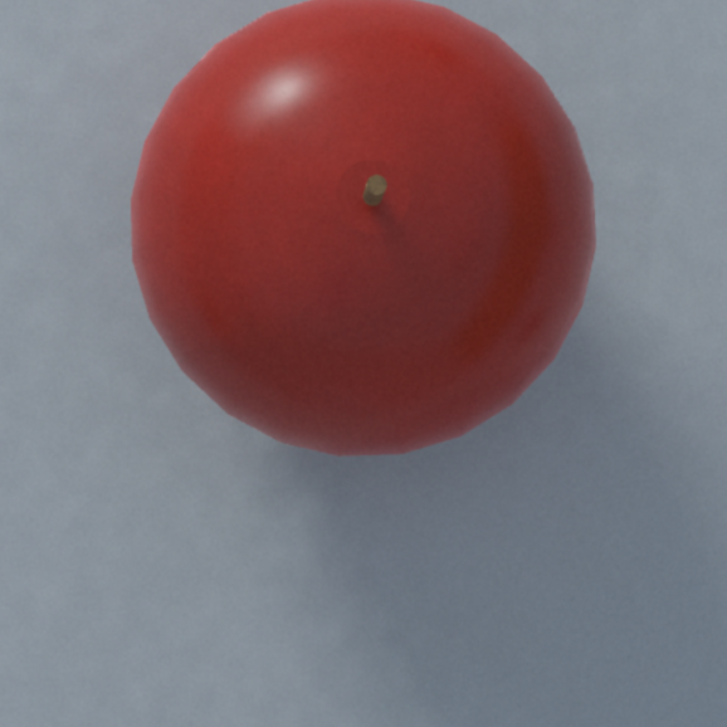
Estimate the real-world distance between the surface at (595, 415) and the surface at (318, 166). Close to 83 millimeters.
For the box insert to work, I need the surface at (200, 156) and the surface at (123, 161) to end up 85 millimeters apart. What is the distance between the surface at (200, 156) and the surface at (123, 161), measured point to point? They're about 57 millimeters apart.
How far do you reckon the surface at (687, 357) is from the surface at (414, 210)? That's roughly 81 millimeters.
